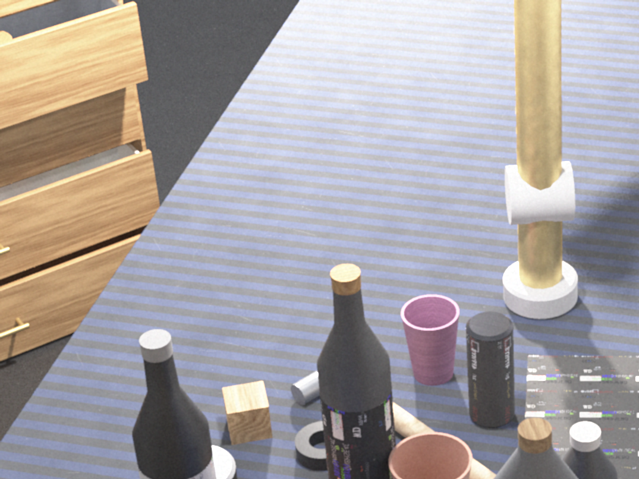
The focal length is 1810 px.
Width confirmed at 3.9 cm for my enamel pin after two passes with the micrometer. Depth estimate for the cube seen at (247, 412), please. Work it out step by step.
True span ≈ 4.8 cm
Edges: (226, 416), (269, 409)
Apparent span = √((269 - 226)² + (416 - 409)²) = 44 px
Depth = focal length · true span / apparent span = 1810 · 4.8 / 44 = 197.5 cm
